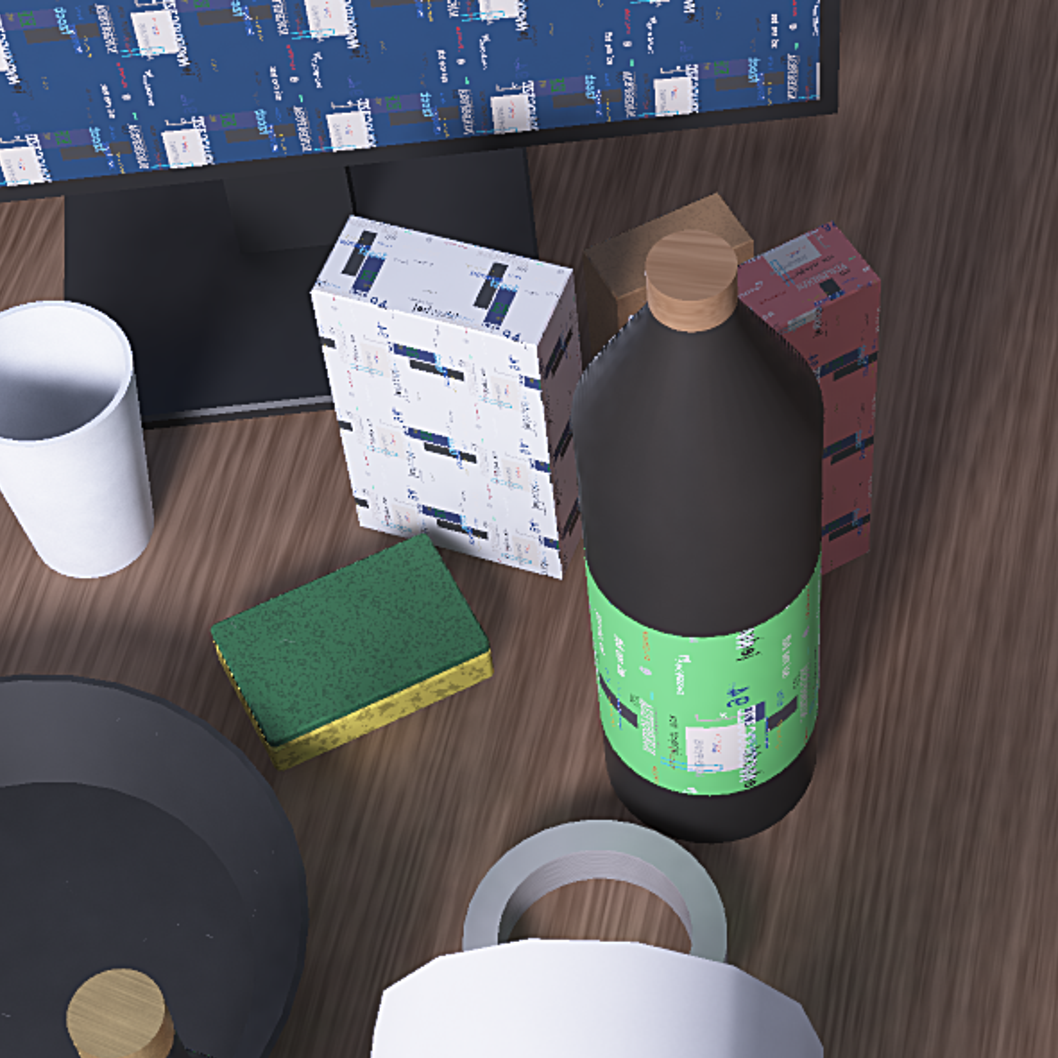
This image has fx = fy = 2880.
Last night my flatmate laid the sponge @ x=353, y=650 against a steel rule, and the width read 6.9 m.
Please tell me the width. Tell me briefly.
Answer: It looks closer to 6.9 centimetres, so I'd double-check that 6.9 m.
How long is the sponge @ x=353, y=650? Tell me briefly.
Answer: I make the sponge @ x=353, y=650 about 10.3 centimetres.
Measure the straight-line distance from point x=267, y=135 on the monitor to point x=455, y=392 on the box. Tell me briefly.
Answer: That's roughly 18.5 centimetres.
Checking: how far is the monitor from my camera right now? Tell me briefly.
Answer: Approximately 126.3 centimetres.
